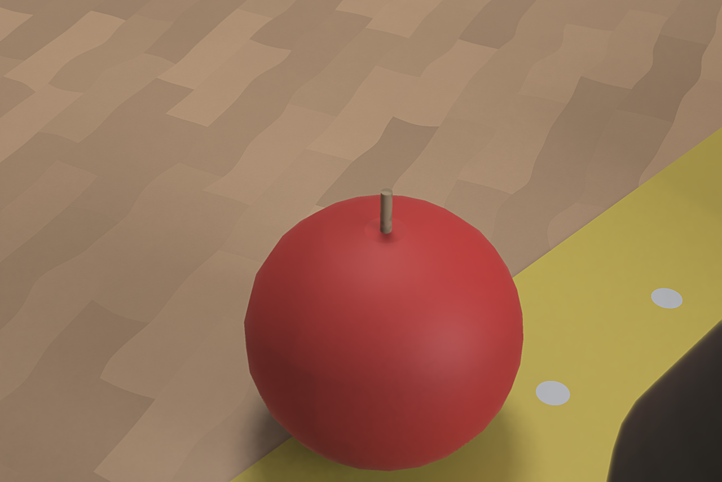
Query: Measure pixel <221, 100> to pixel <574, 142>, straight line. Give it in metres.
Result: 0.121 m
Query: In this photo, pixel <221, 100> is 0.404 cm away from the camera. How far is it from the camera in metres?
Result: 0.404 cm can't be right. It looks like about 0.404 m.
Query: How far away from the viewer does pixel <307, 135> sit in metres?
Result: 0.388 m
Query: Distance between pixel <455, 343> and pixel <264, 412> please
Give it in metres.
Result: 0.069 m
